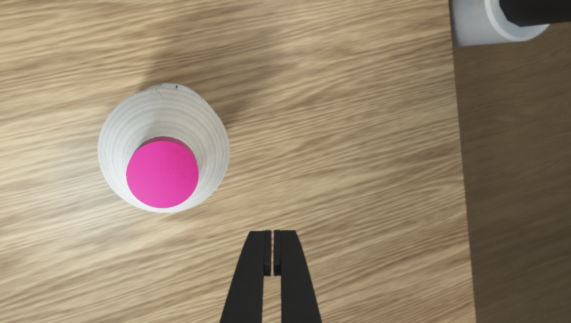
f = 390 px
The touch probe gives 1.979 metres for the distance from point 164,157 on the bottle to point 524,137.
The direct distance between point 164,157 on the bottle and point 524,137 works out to 1.979 metres.
